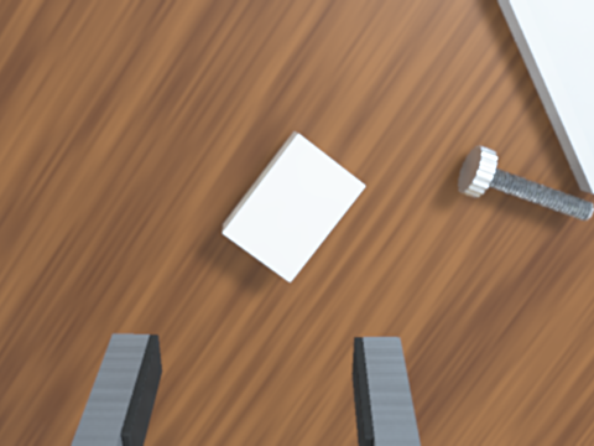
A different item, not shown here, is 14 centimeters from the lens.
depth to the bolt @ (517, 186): 27.1 centimeters
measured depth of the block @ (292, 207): 26 centimeters
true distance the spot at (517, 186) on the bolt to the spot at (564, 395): 9.8 centimeters
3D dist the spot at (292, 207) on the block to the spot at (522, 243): 9.9 centimeters
